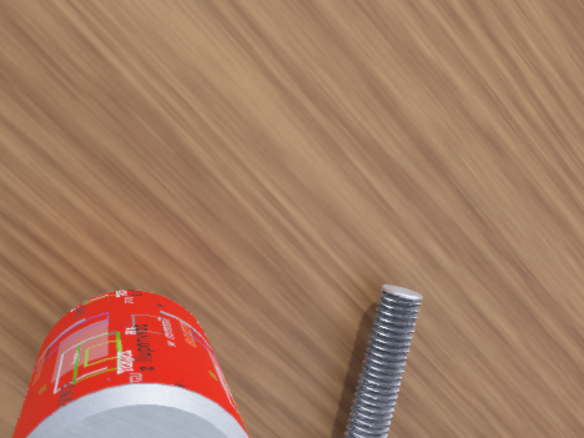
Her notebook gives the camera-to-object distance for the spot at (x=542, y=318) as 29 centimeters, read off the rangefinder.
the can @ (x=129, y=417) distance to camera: 15 centimeters
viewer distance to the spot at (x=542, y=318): 29 centimeters
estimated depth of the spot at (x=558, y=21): 27 centimeters
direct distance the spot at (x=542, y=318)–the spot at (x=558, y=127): 8 centimeters
